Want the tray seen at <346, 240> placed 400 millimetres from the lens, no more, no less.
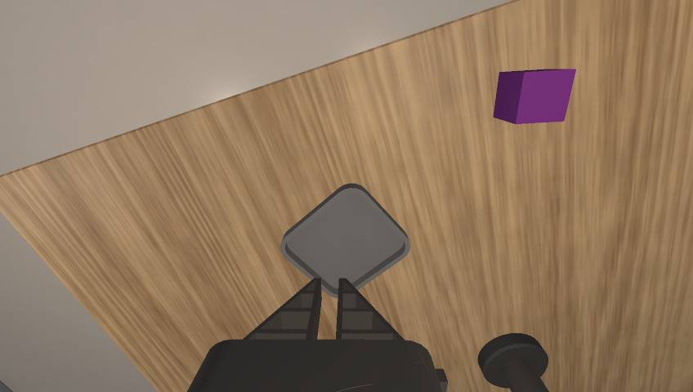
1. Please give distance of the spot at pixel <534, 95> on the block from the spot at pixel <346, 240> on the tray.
Approx. 229 millimetres.
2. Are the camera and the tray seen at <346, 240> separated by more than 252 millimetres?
Yep.
